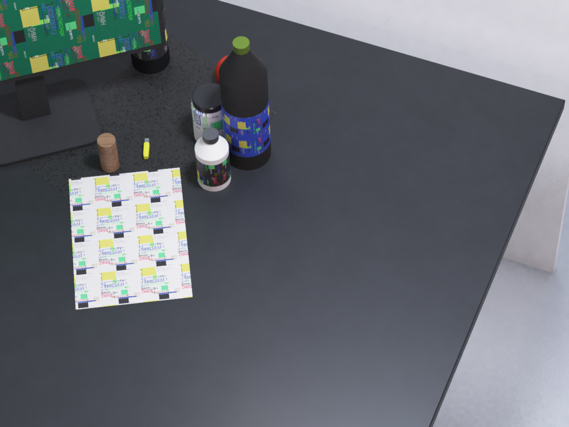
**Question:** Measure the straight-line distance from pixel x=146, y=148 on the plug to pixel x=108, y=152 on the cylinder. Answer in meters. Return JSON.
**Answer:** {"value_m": 0.09}

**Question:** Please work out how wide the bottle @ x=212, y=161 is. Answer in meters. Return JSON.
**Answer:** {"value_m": 0.06}

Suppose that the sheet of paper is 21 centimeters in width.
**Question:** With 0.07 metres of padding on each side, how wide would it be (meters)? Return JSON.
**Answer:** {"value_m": 0.35}

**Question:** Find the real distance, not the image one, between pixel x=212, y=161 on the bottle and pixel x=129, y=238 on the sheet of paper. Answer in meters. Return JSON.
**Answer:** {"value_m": 0.21}

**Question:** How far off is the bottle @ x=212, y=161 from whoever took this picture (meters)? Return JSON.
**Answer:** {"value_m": 3.34}

